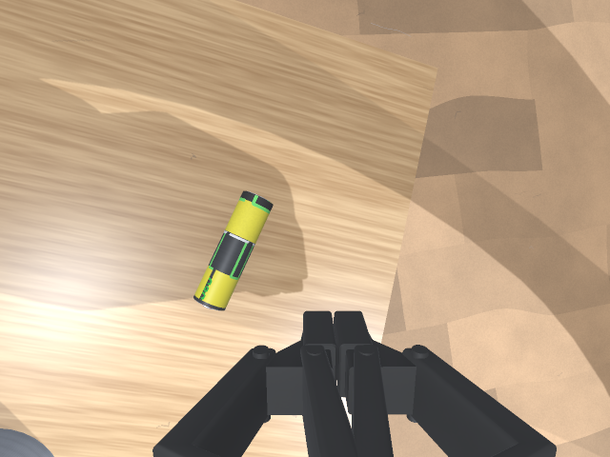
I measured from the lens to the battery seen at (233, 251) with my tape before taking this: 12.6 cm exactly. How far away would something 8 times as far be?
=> 100.8 cm
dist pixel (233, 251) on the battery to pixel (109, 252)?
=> approximately 4.5 cm
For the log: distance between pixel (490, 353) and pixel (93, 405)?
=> approximately 15.8 cm
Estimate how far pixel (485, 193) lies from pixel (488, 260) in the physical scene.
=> approximately 2.9 cm
